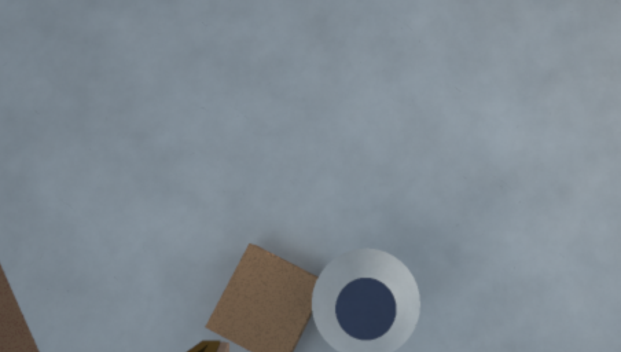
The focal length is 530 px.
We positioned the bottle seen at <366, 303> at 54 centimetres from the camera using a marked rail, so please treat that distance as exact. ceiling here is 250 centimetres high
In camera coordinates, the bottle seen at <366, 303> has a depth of 54 centimetres.
